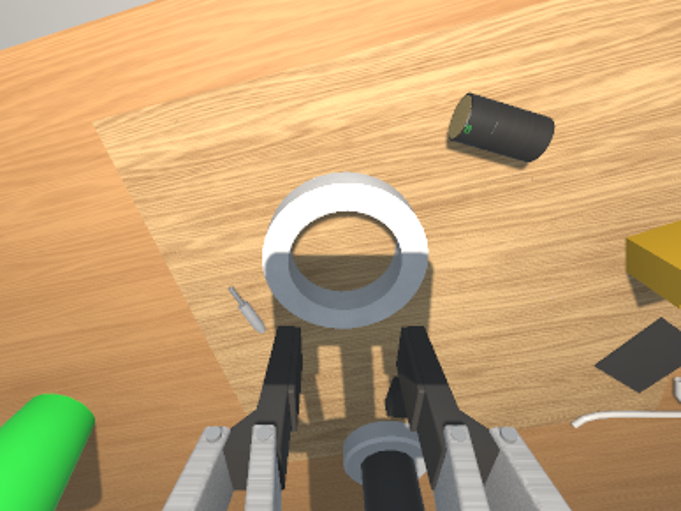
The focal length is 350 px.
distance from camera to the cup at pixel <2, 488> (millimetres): 242
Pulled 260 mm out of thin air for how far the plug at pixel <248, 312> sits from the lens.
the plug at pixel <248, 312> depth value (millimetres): 271
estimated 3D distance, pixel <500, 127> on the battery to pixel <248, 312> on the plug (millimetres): 209
